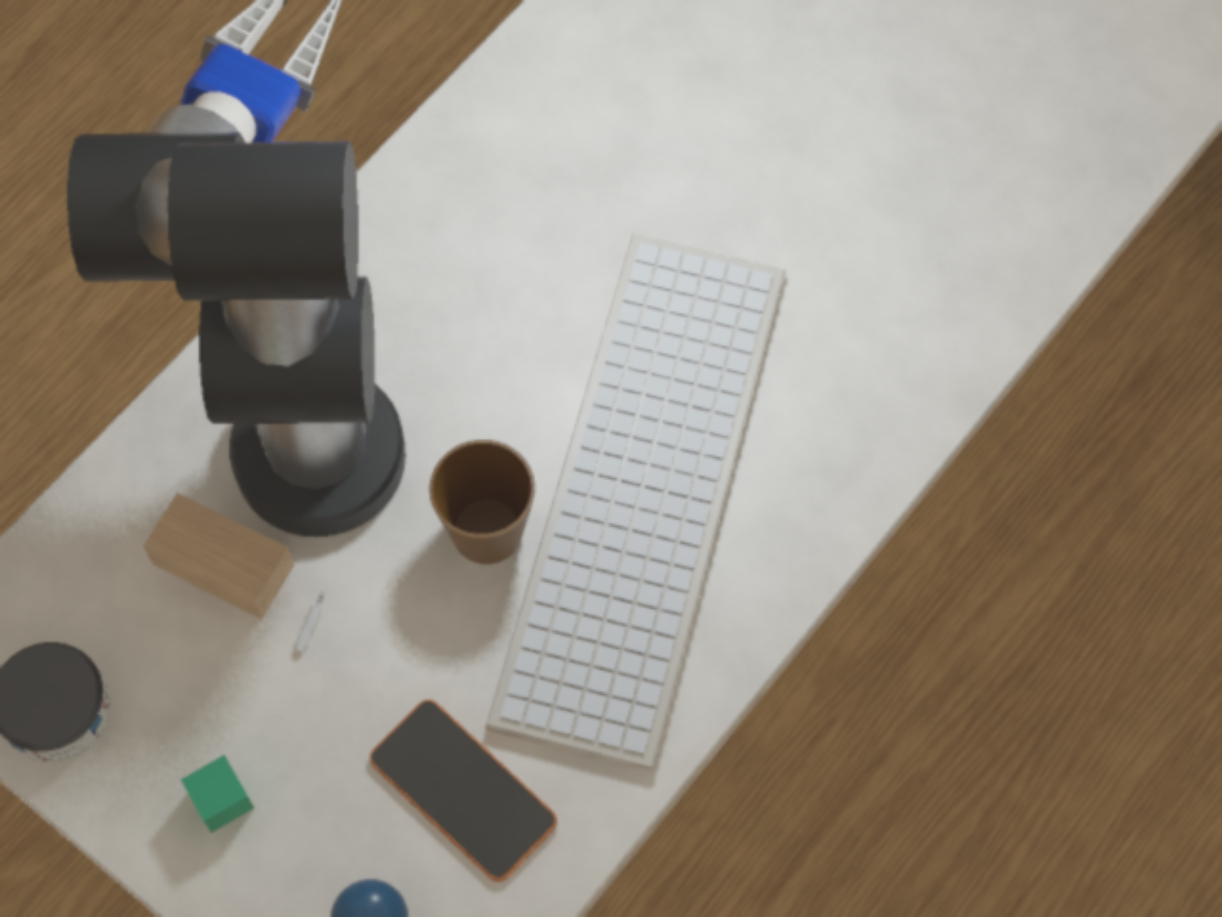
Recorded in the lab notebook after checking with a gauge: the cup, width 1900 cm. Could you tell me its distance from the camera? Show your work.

1900 cm can't be right, so I'll go by the picture.
Actual size: about 8.0 cm
Edges: (430, 502), (531, 502)
Size in pixels = 531 - 430 = 101 px
Focal length: about 2270 px
Depth = focal length * actual size / size in pixels = 2270 * 8.0 / 101 = 179.8 cm
